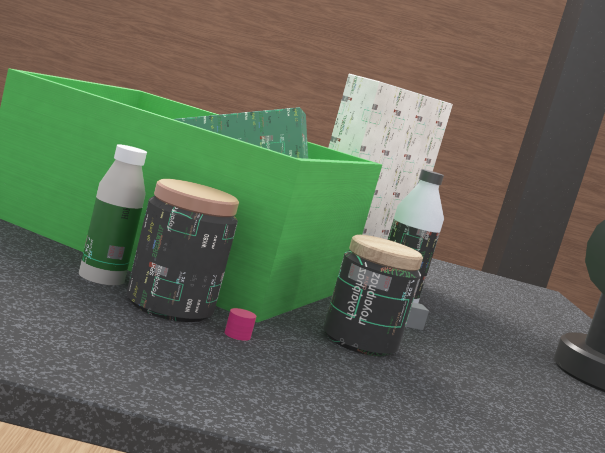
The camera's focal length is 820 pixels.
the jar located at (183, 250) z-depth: 0.749 m
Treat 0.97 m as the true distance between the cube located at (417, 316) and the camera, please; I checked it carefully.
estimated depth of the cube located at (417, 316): 0.97 m
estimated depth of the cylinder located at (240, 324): 0.76 m
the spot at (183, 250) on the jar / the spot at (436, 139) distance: 0.574 m
